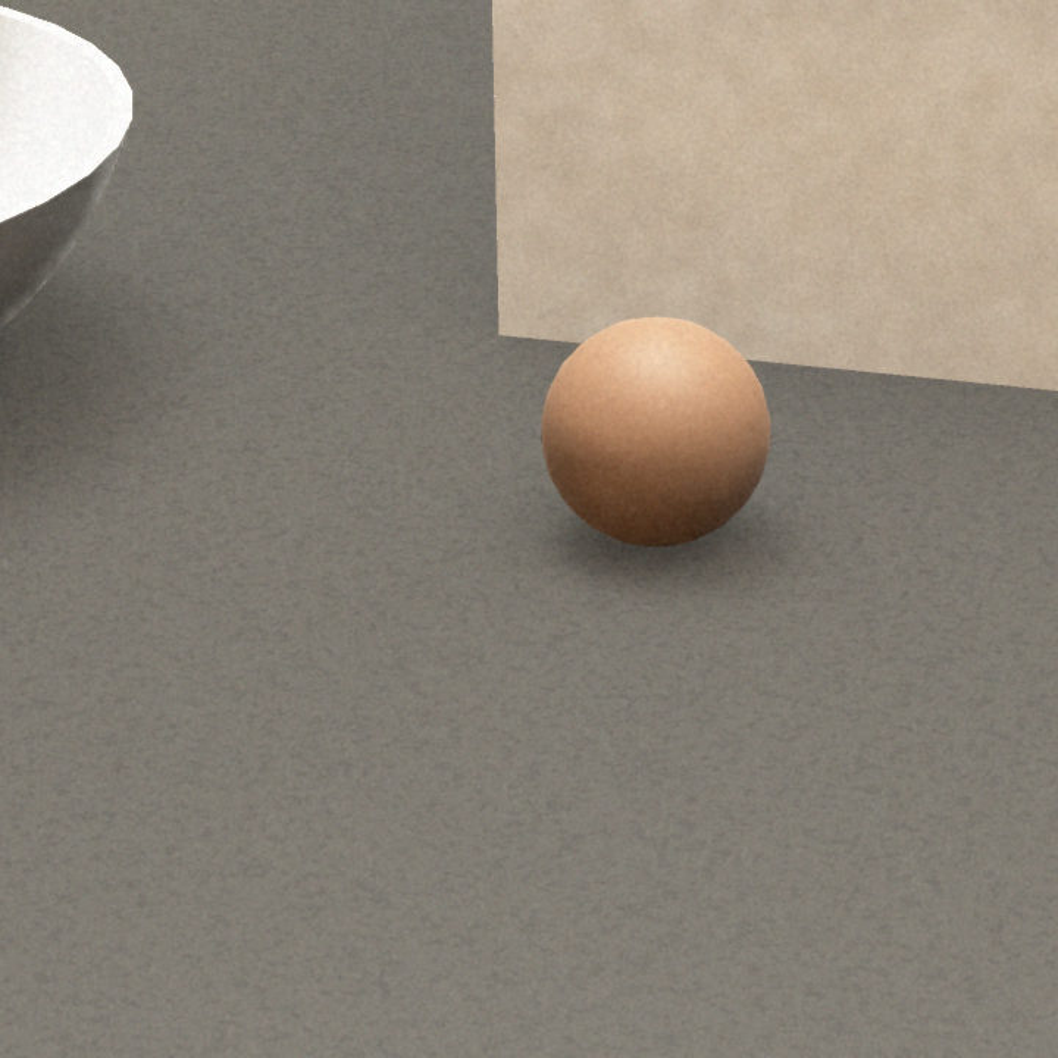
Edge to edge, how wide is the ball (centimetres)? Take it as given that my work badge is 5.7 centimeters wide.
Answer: about 3.6 centimeters
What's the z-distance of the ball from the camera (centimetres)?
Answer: about 66.3 centimeters
